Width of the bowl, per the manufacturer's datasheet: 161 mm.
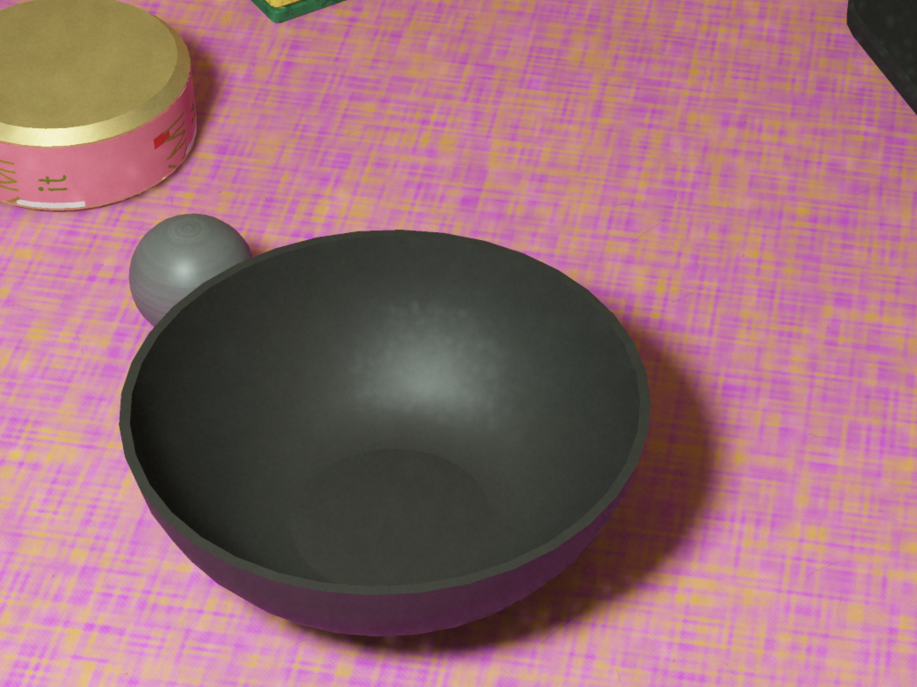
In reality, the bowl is 161 mm wide.
